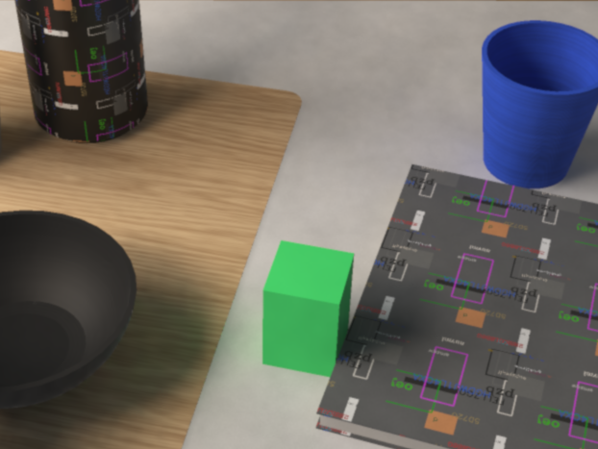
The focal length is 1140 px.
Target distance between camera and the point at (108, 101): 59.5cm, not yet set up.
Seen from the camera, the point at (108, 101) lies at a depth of 69.9cm.
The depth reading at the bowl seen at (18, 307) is 61.1cm.
